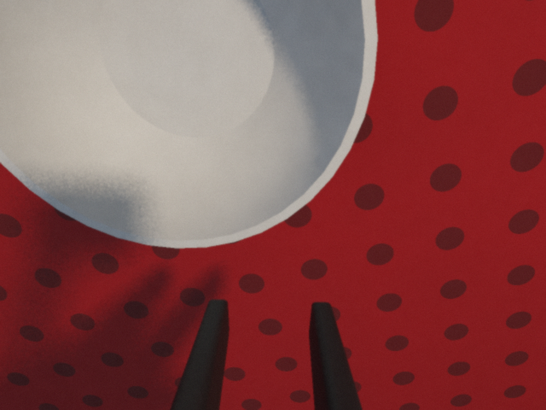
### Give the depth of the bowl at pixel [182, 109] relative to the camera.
132 mm

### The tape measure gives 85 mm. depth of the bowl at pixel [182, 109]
85 mm

